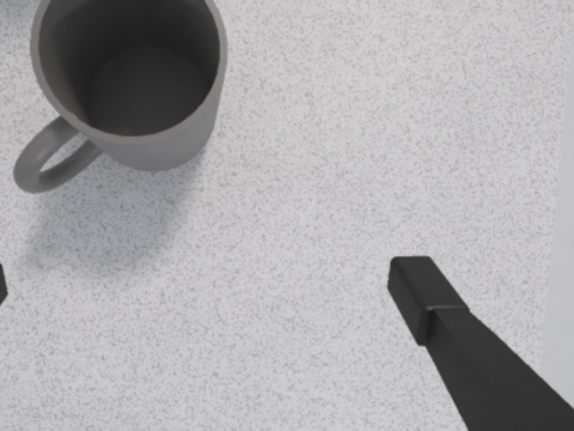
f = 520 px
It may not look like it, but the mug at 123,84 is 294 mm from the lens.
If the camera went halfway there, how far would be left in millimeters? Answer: 147 mm
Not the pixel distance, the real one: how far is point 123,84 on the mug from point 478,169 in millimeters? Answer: ~223 mm
